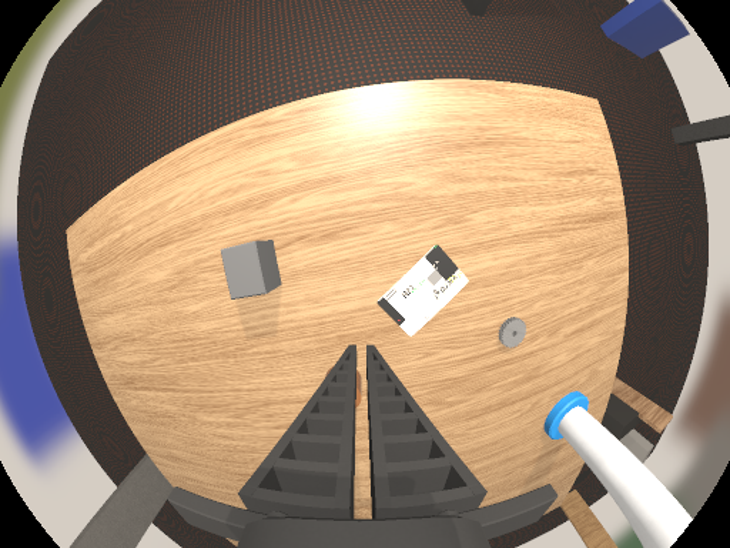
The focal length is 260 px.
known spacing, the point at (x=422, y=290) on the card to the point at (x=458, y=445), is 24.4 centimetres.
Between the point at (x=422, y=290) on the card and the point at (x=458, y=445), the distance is 24.4 centimetres.
